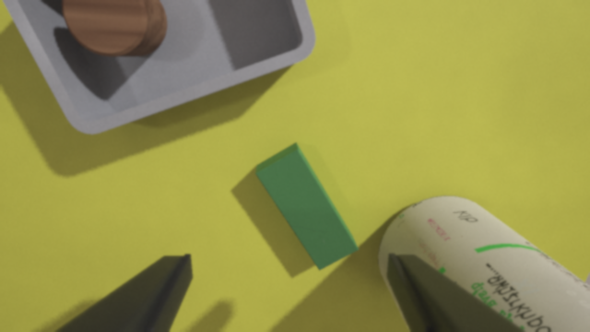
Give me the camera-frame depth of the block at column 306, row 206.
16.9cm
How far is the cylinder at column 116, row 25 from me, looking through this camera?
12.7cm
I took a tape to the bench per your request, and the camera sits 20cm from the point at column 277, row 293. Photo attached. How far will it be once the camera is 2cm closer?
18cm
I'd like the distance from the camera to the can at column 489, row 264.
12.6cm
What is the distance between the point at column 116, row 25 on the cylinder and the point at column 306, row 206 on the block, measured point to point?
10.7cm
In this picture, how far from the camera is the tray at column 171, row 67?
15.8cm
